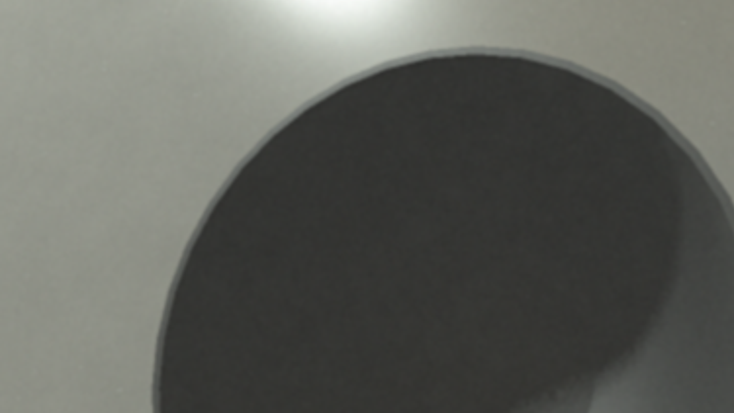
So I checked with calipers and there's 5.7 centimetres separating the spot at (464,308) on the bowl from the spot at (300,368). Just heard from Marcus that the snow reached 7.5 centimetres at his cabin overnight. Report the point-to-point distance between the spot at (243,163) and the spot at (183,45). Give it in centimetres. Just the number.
14.8
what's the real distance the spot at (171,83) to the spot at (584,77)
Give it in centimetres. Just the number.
21.8
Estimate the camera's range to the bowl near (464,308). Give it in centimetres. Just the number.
26.3
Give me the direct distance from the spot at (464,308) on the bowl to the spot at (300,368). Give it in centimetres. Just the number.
5.7
